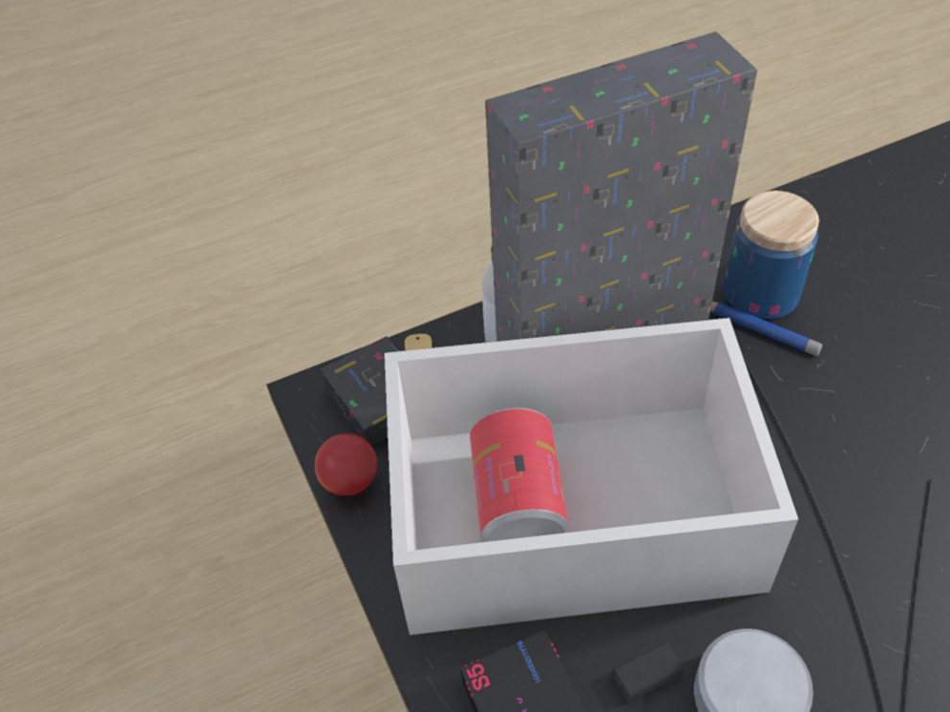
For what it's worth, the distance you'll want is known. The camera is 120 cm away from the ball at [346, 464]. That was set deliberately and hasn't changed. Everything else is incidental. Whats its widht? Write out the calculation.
Distance from the camera = 120.0 cm, as given
Opposite edges: (315, 464), (376, 464)
Span in the image = 376 - 315 = 61 px
Focal length ≈ 1000 px
True span = distance from the camera · span in the image / focal length = 120.0 · 61 / 1000 = 7.3 cm
